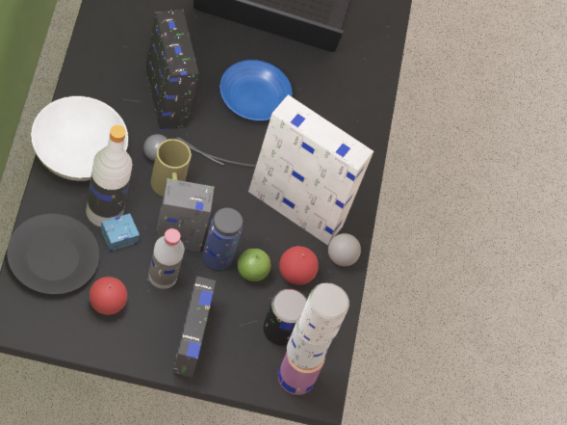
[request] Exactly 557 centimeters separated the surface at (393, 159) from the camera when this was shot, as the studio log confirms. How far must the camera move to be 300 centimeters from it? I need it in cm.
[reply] 257
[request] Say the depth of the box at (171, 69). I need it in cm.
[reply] 411
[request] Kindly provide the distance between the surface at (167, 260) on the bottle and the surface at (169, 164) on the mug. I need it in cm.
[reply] 36
